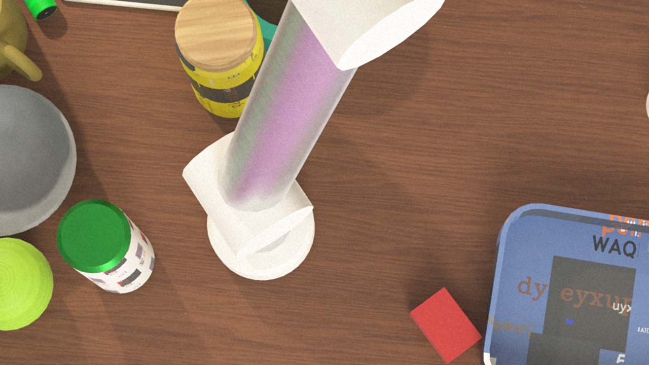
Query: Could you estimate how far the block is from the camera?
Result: 116.5cm.
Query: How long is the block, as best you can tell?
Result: 4.7cm.
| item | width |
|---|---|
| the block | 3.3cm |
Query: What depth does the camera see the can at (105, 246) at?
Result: 105cm.
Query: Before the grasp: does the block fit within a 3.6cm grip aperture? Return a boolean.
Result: True
